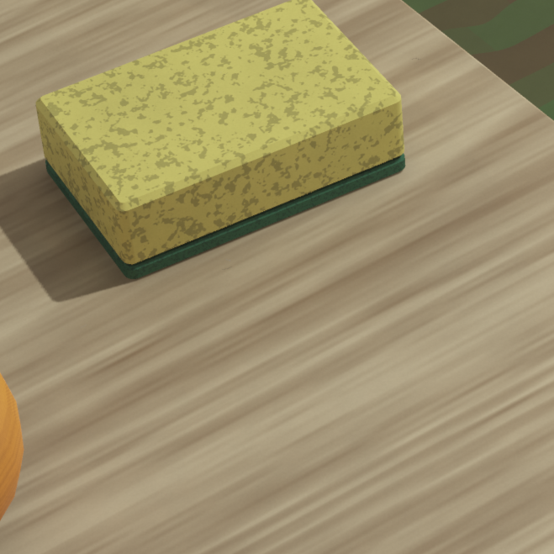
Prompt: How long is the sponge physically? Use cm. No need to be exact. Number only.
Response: 12

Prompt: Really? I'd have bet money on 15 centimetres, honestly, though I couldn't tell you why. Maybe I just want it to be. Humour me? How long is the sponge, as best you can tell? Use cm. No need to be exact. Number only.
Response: 12

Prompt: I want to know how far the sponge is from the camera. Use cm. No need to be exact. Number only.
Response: 98

